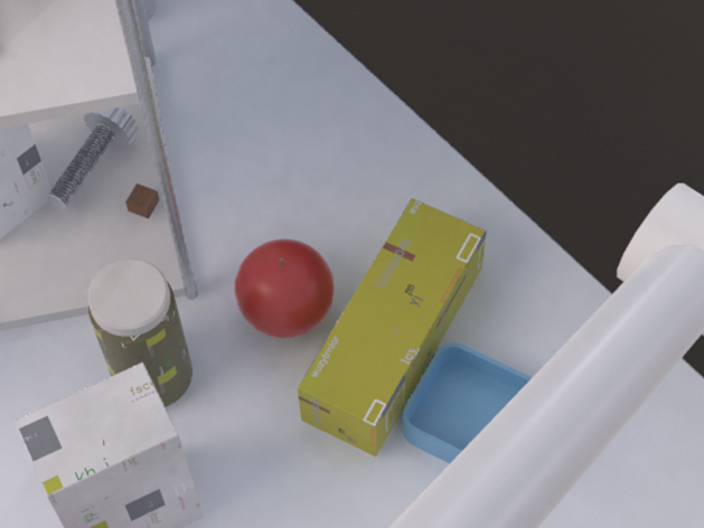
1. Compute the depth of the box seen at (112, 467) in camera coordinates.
1055 mm
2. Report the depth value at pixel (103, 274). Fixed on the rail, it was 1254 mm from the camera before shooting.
1254 mm
